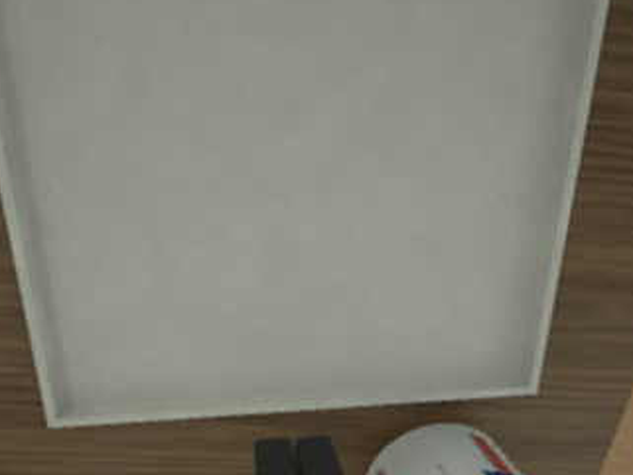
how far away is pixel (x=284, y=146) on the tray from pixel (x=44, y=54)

3.7 inches

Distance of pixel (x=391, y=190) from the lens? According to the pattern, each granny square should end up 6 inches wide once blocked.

8.1 inches

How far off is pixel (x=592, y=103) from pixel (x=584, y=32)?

1.2 inches

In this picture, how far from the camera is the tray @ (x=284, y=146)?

7.6 inches

